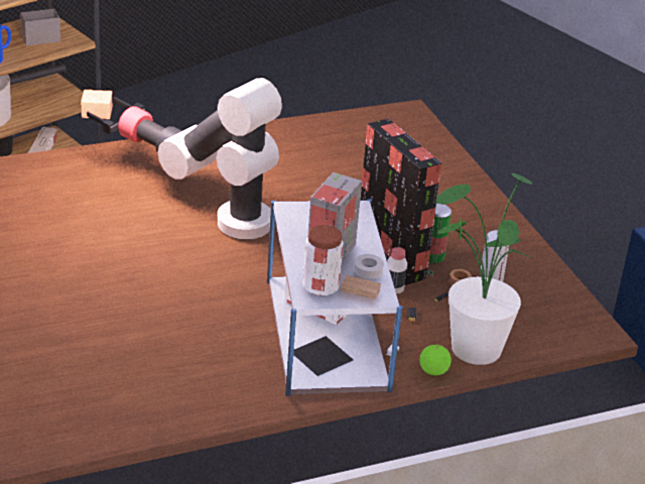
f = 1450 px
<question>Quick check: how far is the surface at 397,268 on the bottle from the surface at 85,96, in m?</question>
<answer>Just about 0.93 m.</answer>
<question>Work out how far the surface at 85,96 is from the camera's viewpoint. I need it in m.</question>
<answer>I'd estimate 3.52 m.</answer>
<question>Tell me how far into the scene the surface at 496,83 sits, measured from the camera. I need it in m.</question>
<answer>It's roughly 6.01 m from the lens.</answer>
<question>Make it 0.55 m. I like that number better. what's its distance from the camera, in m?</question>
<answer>About 6.01 m from the camera.</answer>
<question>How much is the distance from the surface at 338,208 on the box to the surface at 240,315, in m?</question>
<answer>Looks like 0.42 m.</answer>
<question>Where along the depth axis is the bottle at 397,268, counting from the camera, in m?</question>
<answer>Roughly 3.14 m from the viewpoint.</answer>
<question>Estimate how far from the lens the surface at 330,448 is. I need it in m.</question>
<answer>Estimated at 4.12 m.</answer>
